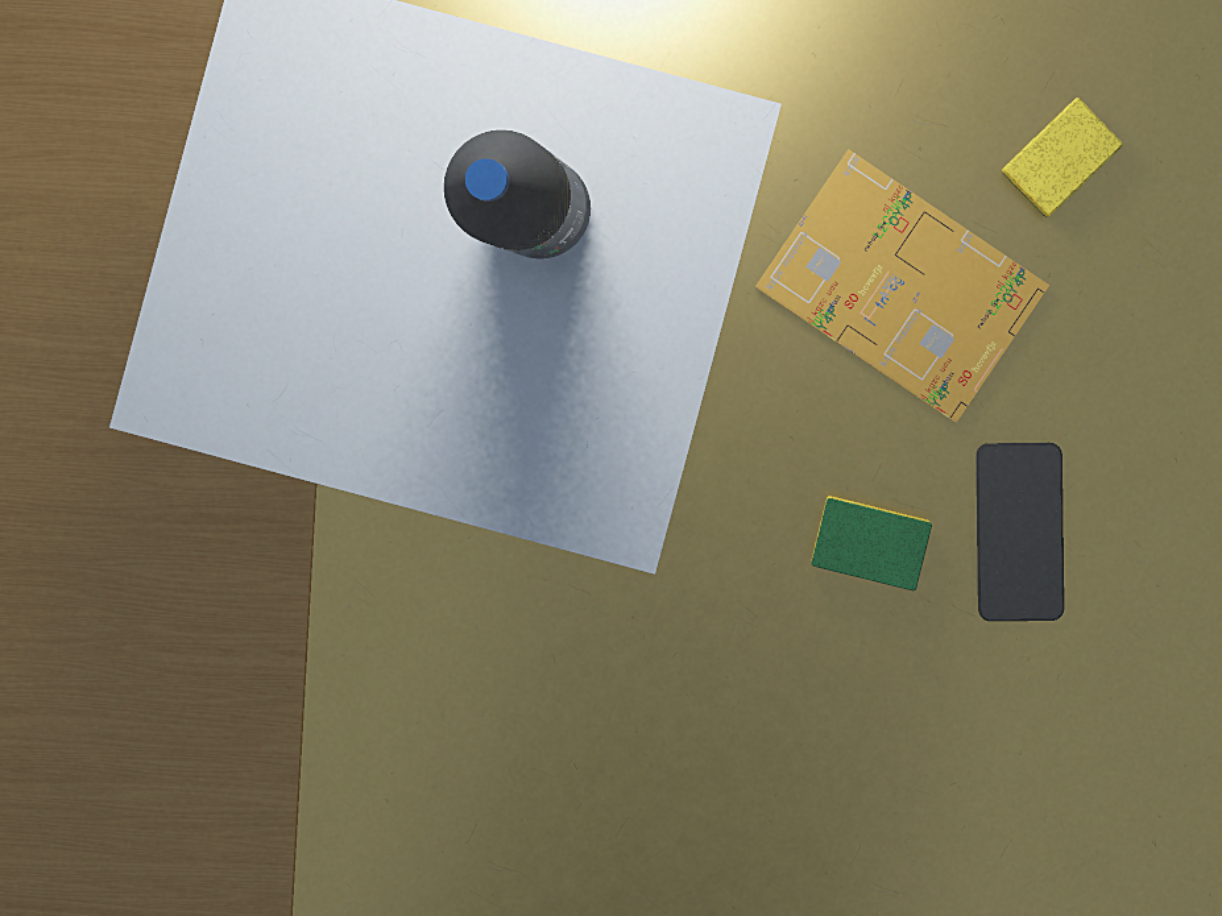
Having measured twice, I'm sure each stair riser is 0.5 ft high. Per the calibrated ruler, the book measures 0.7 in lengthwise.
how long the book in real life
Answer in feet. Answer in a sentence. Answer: I think there's been a mix-up: it looks like 0.7 ft, not 0.7 in.
